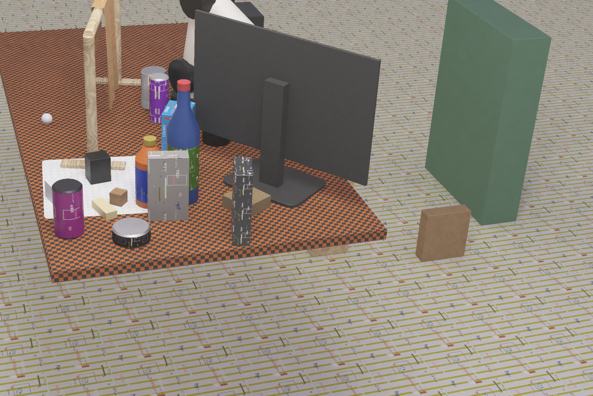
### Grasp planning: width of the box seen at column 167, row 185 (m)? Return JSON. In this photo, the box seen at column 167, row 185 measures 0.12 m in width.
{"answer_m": 0.12}

